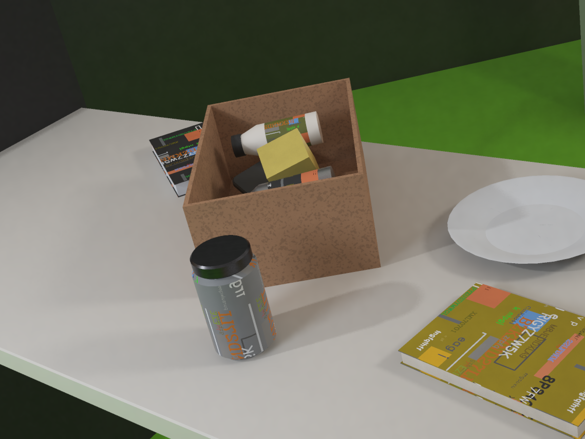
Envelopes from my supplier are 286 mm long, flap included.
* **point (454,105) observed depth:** 3260 mm
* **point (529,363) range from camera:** 781 mm
